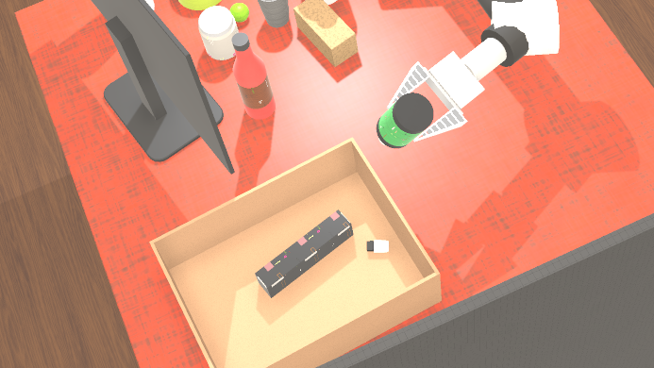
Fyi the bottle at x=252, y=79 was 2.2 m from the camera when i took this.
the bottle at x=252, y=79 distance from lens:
2.2 m.
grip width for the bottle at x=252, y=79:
0.06 m.
